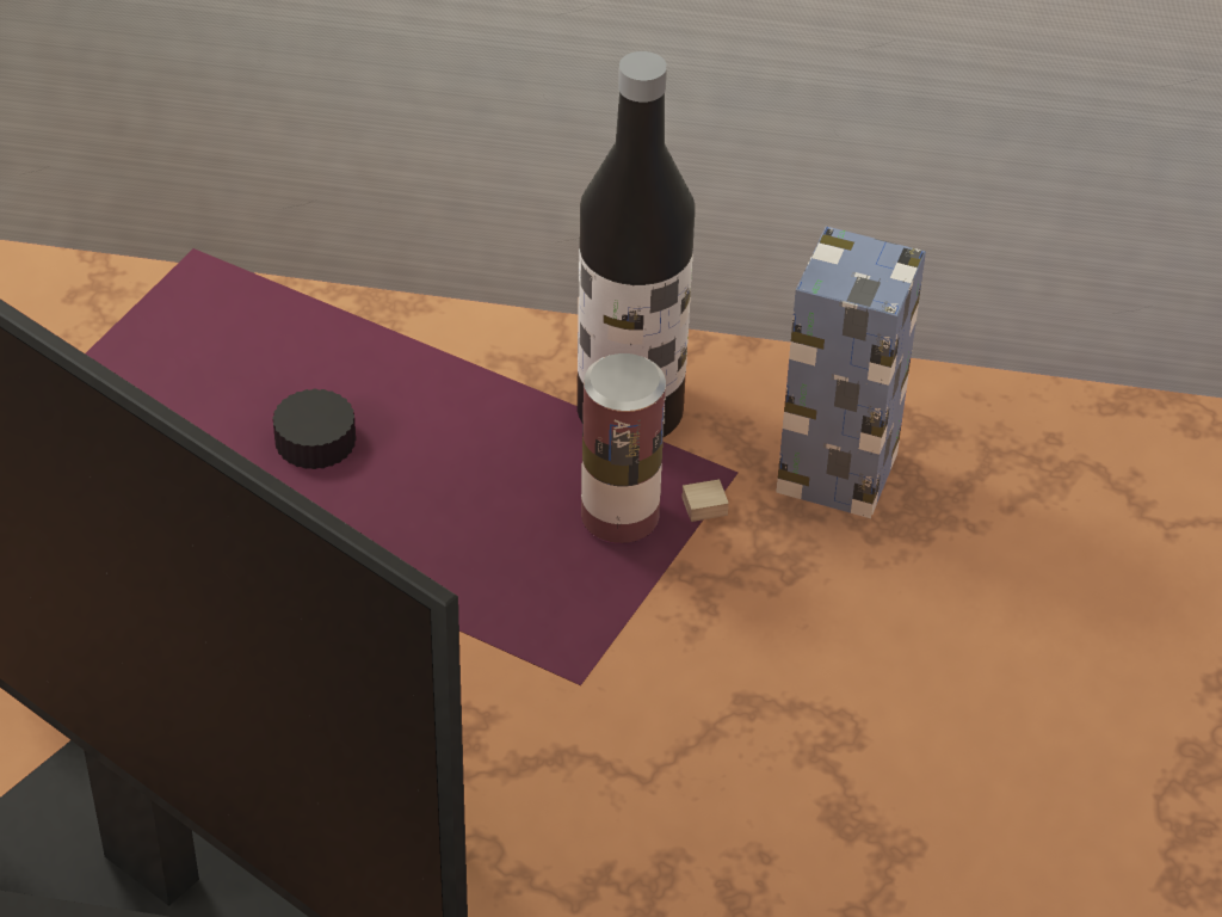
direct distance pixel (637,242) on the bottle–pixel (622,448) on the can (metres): 0.13
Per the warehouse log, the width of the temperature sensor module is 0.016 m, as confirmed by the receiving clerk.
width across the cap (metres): 0.06
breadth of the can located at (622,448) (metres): 0.05
